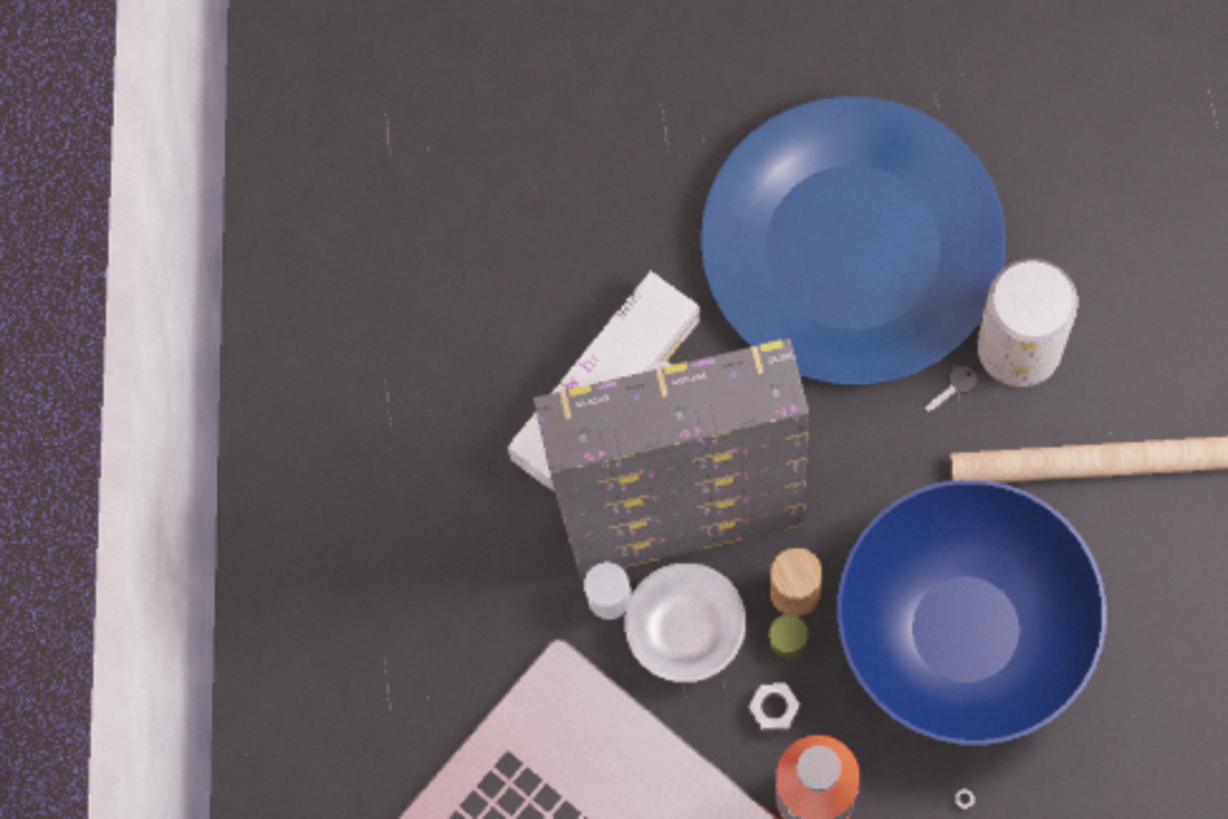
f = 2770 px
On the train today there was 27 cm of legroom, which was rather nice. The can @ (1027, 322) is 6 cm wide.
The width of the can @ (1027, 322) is 6 cm.
